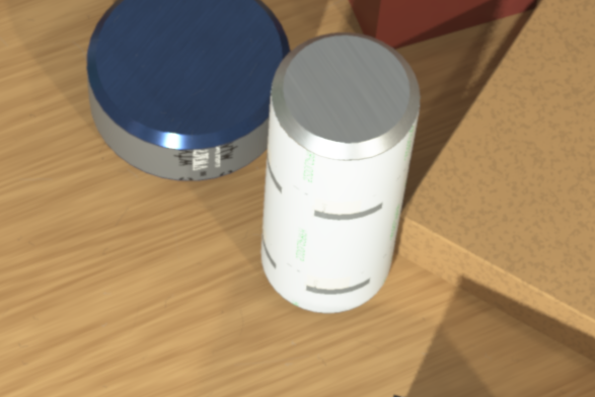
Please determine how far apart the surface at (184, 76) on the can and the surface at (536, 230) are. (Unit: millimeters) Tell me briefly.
About 156 millimetres.
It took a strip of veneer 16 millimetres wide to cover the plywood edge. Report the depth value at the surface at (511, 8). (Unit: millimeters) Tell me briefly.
Close to 923 millimetres.
